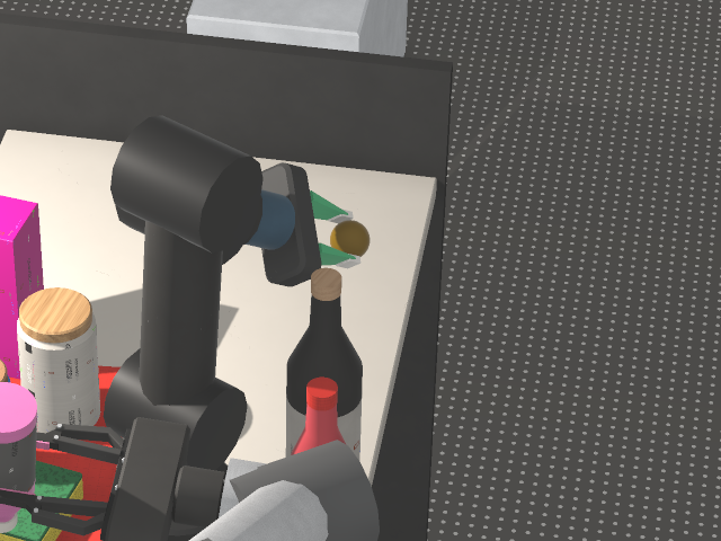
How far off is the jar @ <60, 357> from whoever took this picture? Approximately 2.8 m.
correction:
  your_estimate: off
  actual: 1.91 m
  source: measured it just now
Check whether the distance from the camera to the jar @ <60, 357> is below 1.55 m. No
